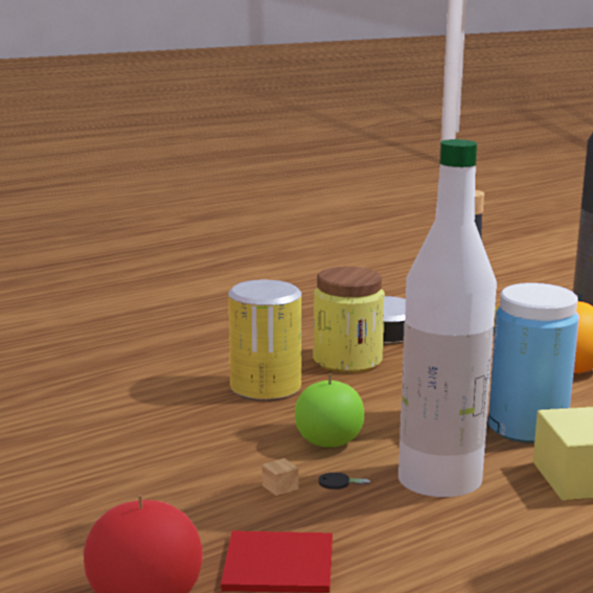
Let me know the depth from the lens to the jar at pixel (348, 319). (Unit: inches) 50.1 inches
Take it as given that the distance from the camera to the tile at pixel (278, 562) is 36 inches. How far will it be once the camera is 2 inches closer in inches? 34 inches
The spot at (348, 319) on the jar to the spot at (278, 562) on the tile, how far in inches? 16.5 inches
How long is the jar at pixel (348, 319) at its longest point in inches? 4.6 inches
